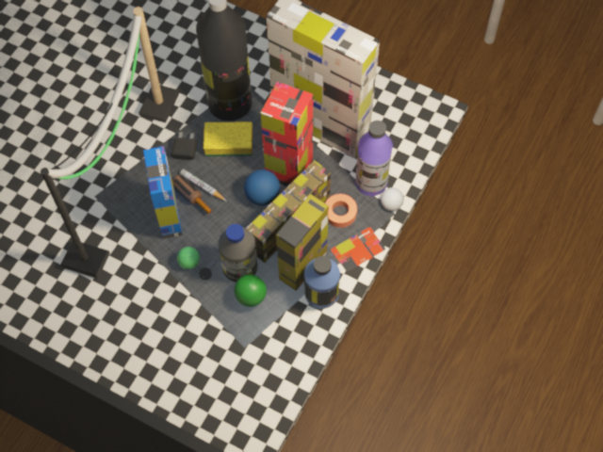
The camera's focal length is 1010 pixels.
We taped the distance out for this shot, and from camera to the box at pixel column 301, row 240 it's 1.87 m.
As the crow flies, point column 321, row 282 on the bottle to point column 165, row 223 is 0.35 m.
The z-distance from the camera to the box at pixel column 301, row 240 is 1.87 m.
